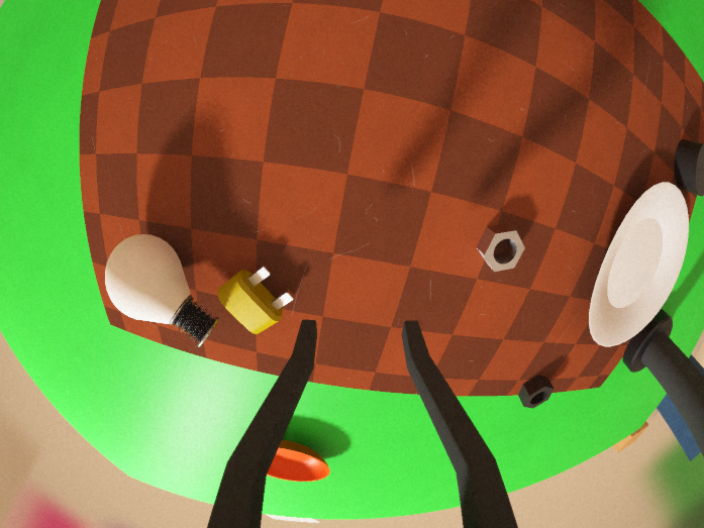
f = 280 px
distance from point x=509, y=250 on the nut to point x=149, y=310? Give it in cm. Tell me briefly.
That's roughly 22.8 cm.

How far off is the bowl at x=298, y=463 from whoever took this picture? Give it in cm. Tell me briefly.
It's roughly 29.7 cm from the lens.

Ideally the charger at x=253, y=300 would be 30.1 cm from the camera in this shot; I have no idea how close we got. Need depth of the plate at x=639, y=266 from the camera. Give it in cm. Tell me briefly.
Roughly 16.6 cm.

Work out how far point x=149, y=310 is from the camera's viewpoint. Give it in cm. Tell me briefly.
Maybe 13.7 cm.

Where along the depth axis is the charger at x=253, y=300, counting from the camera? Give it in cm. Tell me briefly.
Its depth is about 16.7 cm.

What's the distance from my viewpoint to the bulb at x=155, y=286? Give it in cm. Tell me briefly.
It's roughly 13.6 cm from the lens.

